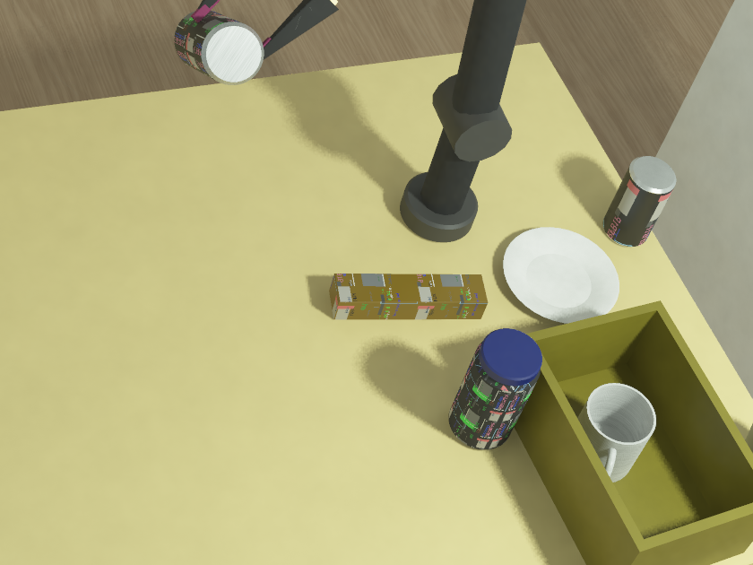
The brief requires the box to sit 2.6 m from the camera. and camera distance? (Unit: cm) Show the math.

True size ≈ 5.6 cm
Endpoints: (408, 273), (408, 318)
Size in the image = 318 - 273 = 45 px
Focal length ≈ 1580 px
Distance = focal length × true size / size in the image = 1580 × 5.6 / 45 = 196.6 cm
